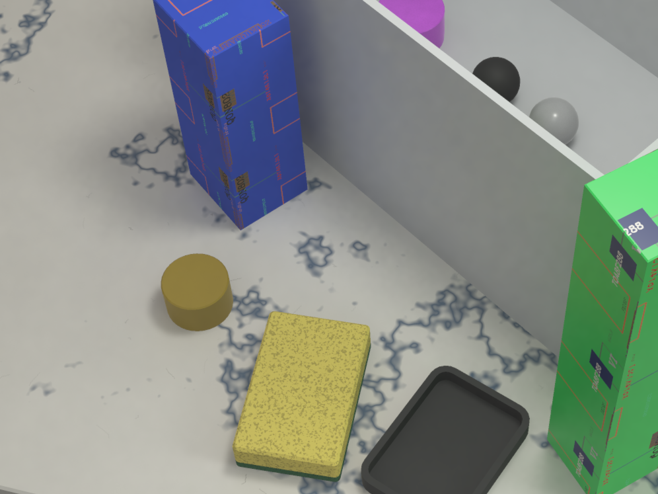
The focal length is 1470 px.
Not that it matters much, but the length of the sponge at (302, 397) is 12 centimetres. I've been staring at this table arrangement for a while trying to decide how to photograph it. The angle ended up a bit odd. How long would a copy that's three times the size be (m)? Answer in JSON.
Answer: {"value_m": 0.36}
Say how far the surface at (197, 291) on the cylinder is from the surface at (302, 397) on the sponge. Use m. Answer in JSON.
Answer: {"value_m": 0.12}
